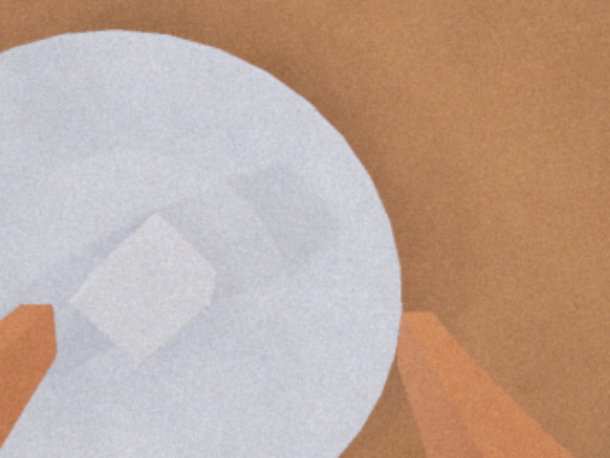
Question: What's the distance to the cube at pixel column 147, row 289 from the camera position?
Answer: The camera is separated from the cube at pixel column 147, row 289 by 236 mm.

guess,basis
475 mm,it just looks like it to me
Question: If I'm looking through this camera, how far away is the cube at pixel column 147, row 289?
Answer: Measured from the camera, the cube at pixel column 147, row 289 is 236 mm away.

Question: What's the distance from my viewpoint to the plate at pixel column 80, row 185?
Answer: The distance between the lens and the plate at pixel column 80, row 185 is 262 mm.

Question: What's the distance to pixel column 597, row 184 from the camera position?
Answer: In camera coordinates, pixel column 597, row 184 has a depth of 283 mm.

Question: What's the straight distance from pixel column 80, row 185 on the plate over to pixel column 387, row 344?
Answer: The straight-line distance between pixel column 80, row 185 on the plate and pixel column 387, row 344 is 165 mm.

